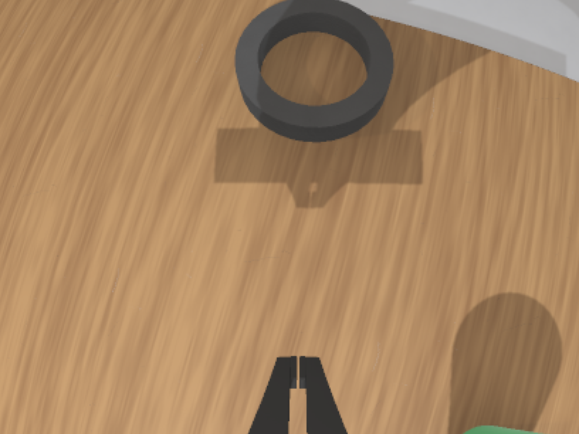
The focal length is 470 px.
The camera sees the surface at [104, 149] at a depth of 0.317 m.
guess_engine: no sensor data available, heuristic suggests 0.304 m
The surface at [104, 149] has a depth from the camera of 0.317 m.
